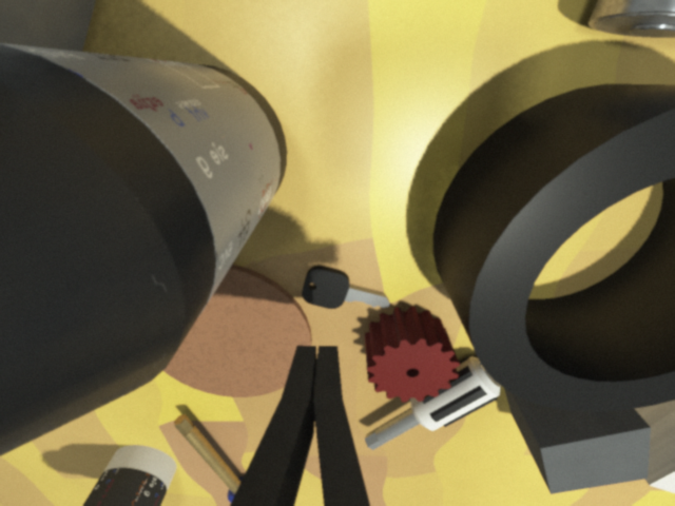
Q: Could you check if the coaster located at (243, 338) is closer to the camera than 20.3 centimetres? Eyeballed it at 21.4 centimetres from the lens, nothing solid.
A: Yes
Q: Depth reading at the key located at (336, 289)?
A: The camera sees the key located at (336, 289) at a depth of 14.9 centimetres.
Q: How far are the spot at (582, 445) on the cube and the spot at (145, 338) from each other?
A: The direct distance between the spot at (582, 445) on the cube and the spot at (145, 338) works out to 18 centimetres.
